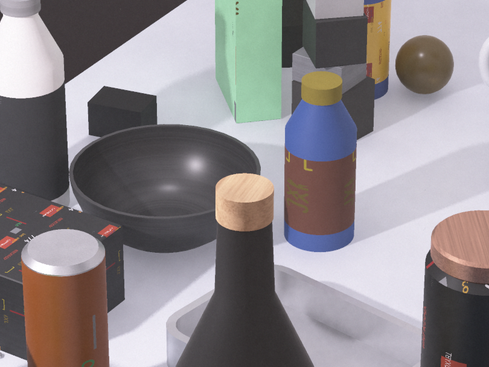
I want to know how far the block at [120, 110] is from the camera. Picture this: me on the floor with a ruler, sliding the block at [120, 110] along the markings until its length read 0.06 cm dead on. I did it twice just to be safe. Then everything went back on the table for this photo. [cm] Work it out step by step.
0.06 cm can't be right, so I'll go by the picture.
True span ≈ 5.6 cm
Opposite edges: (88, 111), (156, 110)
Apparent span = √((156 - 88)² + (111 - 110)²) = 68 px
Focal length ≈ 2170 px
Depth = focal length × true span / apparent span = 2170 × 5.6 / 68 = 178.7 cm
